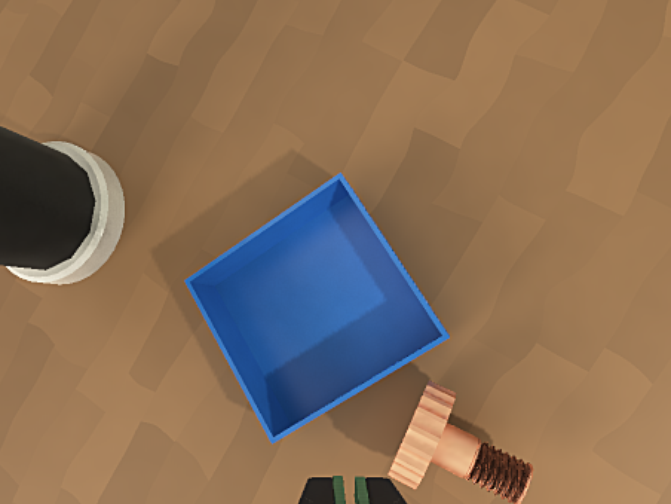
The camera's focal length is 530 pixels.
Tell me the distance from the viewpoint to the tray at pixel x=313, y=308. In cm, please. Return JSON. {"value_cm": 29.2}
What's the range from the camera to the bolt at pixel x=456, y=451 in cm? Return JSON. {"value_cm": 23.9}
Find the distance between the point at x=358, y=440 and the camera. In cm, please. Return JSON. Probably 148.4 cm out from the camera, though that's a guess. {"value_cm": 28.1}
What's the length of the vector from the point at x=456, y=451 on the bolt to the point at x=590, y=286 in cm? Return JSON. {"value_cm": 10.4}
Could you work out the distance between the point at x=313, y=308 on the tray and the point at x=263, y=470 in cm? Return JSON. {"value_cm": 9.4}
